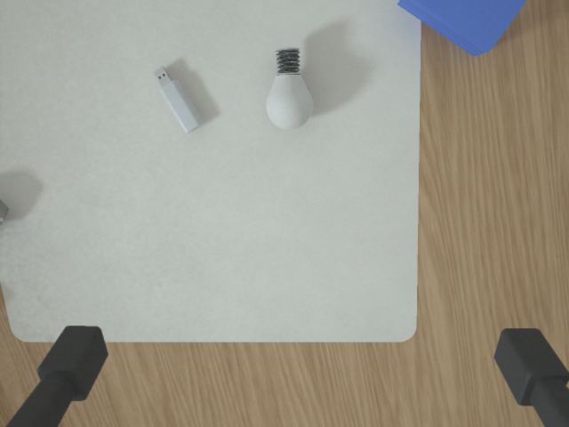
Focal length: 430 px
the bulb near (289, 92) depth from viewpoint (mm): 281
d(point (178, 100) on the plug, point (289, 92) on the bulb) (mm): 84
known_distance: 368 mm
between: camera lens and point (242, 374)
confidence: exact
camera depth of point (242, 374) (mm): 368
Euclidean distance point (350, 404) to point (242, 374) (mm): 95
